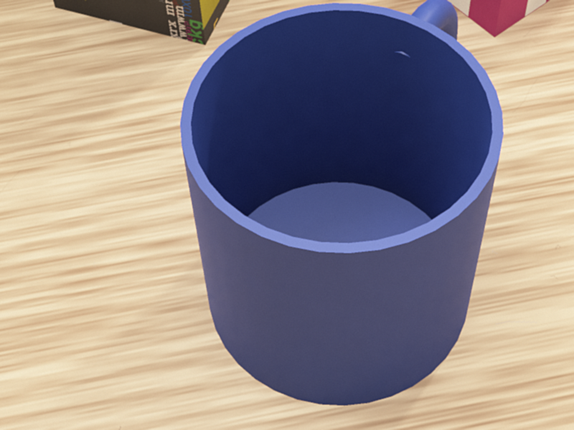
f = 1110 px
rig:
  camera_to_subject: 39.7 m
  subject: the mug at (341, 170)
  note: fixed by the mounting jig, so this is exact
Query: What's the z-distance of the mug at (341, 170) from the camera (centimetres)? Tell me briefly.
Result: It looks closer to 39.7 cm, so I'd double-check that 39.7 m.
